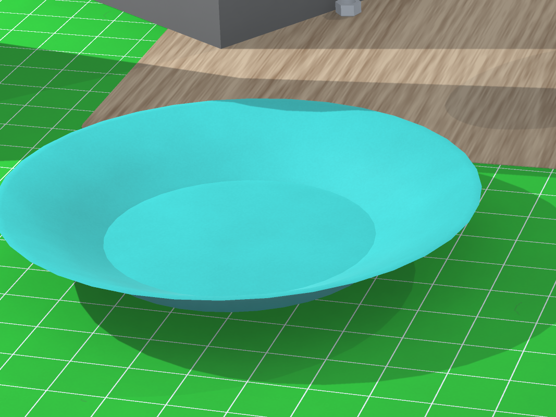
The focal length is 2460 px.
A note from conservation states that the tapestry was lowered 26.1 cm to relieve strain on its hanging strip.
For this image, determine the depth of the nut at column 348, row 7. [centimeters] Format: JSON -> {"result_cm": 105.3}
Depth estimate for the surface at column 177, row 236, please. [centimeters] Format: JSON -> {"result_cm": 85.1}
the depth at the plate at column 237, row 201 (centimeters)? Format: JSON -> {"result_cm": 87.6}
